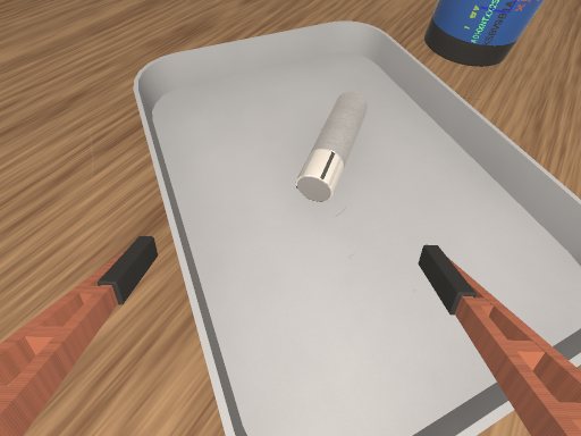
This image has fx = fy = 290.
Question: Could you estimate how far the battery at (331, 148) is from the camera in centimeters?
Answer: 13.3

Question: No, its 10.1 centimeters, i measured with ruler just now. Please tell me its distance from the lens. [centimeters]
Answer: 10.1

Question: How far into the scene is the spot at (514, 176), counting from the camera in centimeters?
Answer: 10.6

